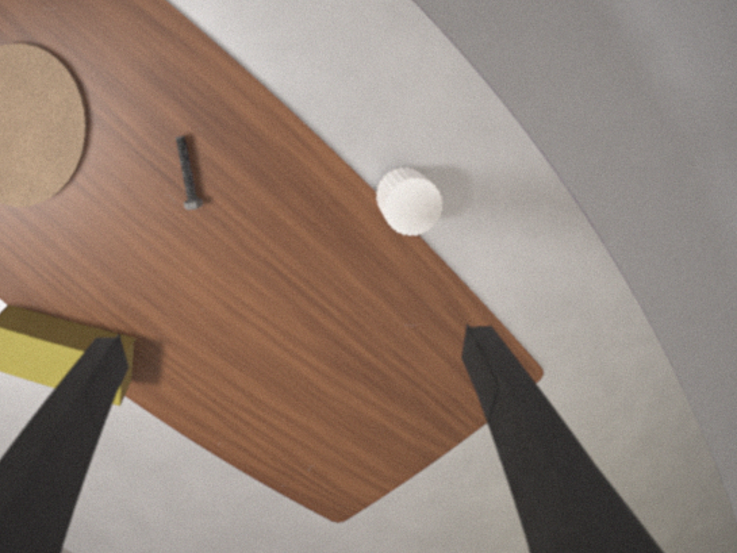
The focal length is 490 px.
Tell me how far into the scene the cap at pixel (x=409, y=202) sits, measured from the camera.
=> 24.7 centimetres
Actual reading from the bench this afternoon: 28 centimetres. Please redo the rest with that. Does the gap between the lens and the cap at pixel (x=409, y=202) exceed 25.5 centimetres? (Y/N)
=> Y
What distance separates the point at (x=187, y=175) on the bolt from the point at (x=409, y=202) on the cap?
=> 13.4 centimetres
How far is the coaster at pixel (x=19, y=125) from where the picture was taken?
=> 24.3 centimetres
